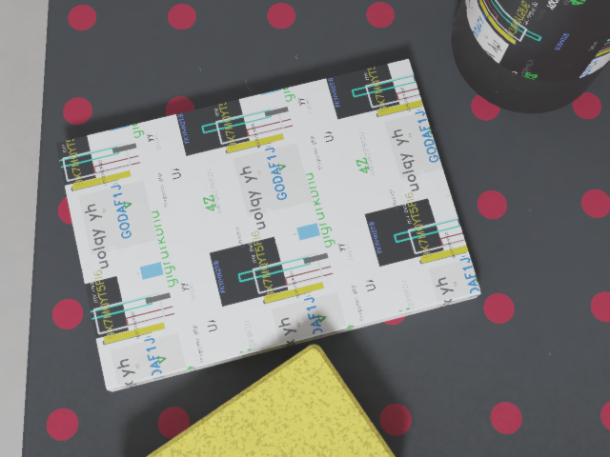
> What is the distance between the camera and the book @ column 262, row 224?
417 mm.
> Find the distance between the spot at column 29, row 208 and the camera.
1231 mm.
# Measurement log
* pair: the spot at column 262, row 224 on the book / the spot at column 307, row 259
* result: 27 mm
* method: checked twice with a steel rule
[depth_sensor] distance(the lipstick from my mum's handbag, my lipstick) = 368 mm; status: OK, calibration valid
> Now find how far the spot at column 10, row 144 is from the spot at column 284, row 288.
960 mm.
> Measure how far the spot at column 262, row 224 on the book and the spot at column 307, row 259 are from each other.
27 mm.
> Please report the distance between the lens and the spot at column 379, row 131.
436 mm.
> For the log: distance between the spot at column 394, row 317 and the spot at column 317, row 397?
60 mm.
